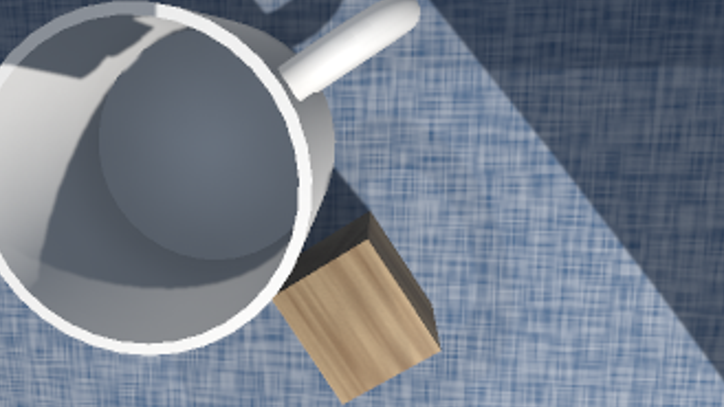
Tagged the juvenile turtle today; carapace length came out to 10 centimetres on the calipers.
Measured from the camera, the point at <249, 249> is 26.2 centimetres away.
